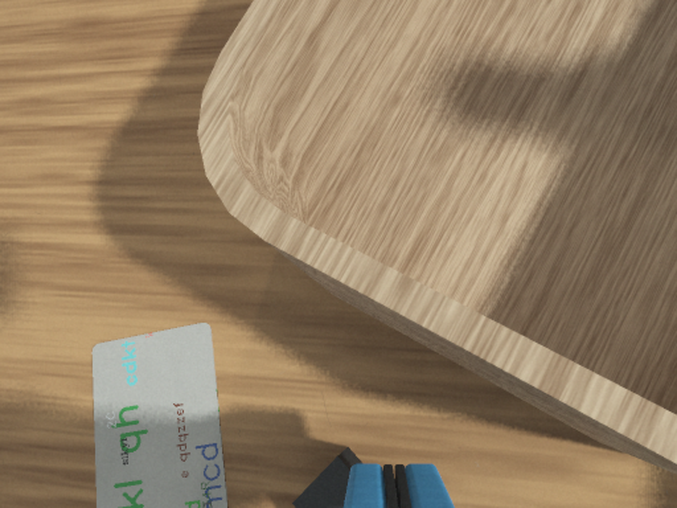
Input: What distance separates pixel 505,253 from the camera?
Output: 18.2 cm
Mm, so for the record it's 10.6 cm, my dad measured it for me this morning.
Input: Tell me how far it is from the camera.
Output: 10.6 cm
